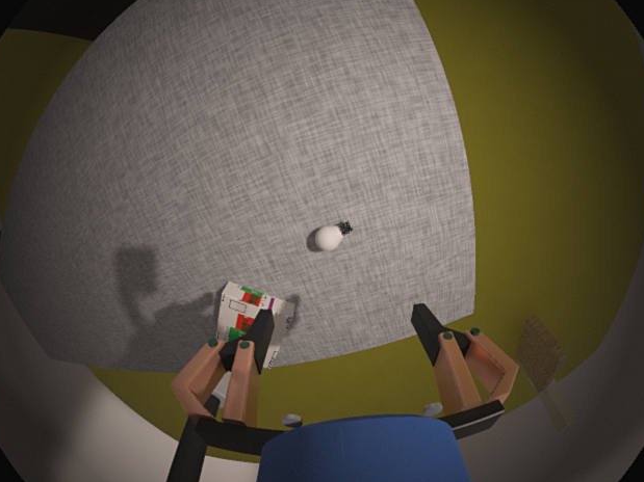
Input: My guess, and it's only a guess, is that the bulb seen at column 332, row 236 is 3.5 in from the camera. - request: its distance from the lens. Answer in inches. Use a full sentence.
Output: The depth of the bulb seen at column 332, row 236 is 8.5 in.
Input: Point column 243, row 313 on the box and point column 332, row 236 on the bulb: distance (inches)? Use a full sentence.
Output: As the crow flies, point column 243, row 313 on the box to point column 332, row 236 on the bulb is 5.3 in.
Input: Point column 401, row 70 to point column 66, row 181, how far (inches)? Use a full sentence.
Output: Going straight from point column 401, row 70 to point column 66, row 181 covers 18.7 in.
